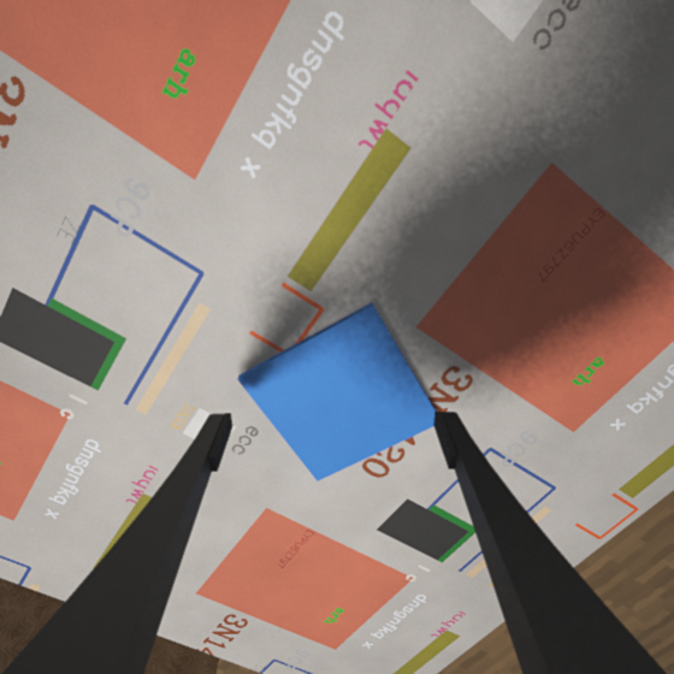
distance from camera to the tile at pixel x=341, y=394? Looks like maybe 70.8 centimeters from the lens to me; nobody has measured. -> 17.5 centimeters
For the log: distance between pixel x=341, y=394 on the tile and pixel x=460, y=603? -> 15 centimeters
